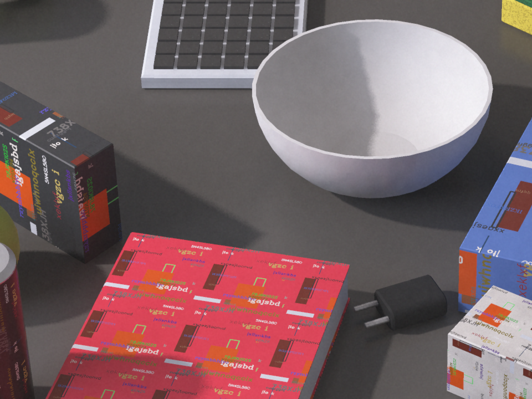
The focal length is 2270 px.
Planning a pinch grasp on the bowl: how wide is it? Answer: 0.6 feet
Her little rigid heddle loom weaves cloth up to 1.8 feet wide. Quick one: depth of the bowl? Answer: About 5.9 feet from the camera.
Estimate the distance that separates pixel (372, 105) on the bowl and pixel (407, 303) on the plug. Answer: Roughly 0.8 feet.
